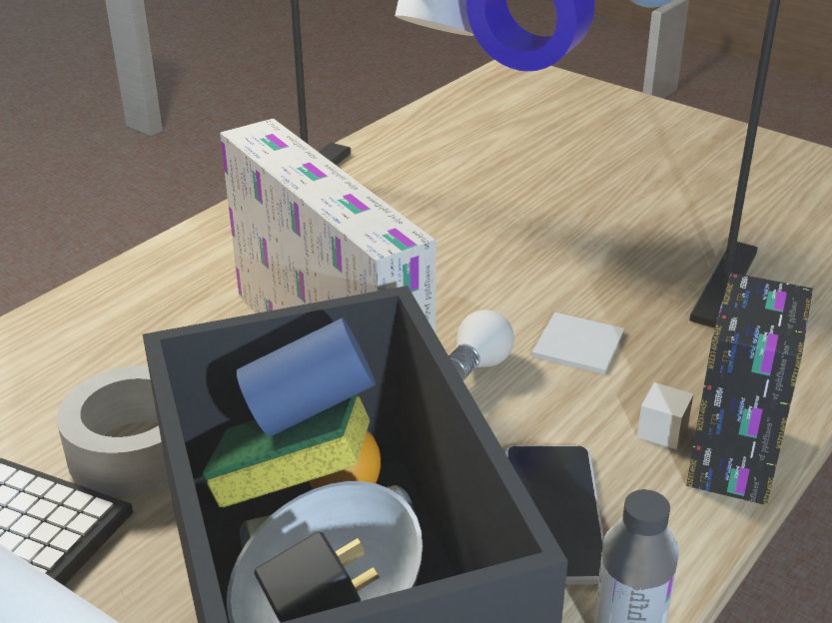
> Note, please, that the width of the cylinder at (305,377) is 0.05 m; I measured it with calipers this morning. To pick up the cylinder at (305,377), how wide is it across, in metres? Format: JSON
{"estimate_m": 0.05}
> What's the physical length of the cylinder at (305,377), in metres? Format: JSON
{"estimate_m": 0.08}
